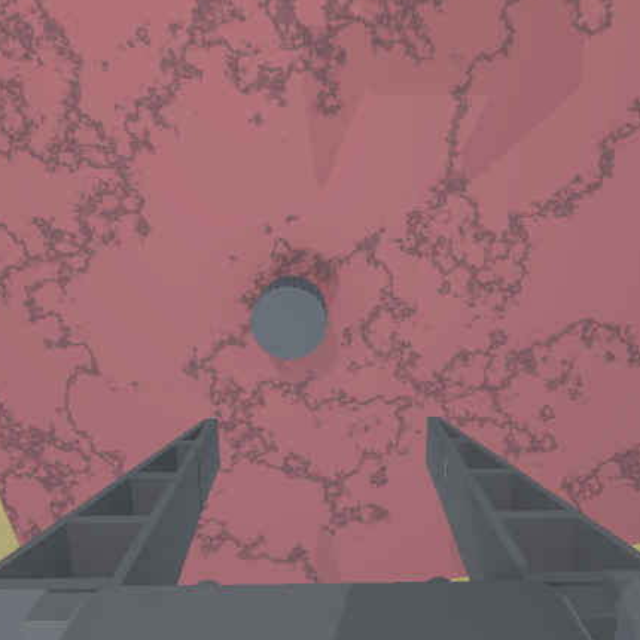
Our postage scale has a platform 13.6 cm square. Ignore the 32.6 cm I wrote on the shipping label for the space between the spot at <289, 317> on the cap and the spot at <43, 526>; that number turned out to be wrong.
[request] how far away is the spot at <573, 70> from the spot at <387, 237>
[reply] roughly 13 cm
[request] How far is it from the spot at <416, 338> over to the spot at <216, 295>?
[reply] roughly 12 cm
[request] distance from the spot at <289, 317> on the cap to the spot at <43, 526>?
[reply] roughly 22.2 cm
